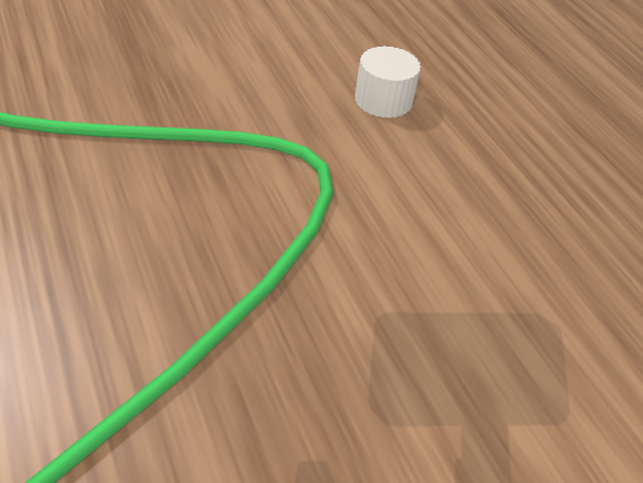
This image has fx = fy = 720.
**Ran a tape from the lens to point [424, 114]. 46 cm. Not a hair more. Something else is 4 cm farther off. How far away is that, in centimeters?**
50

